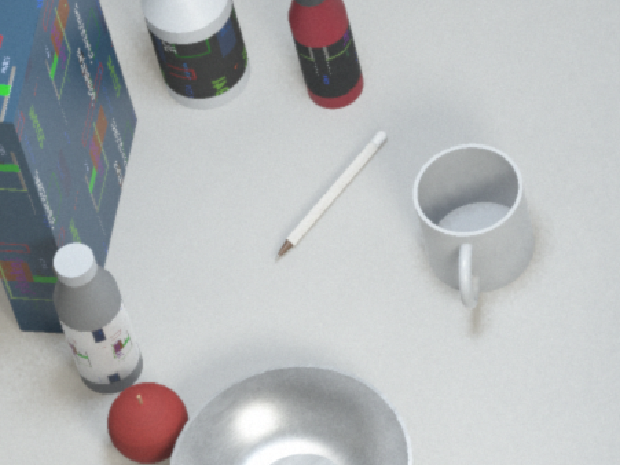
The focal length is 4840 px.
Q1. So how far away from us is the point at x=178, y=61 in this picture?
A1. 3.7 metres

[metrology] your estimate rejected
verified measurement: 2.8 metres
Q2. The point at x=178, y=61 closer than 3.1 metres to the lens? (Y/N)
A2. Y

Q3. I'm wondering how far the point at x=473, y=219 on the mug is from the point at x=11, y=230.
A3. 0.3 metres

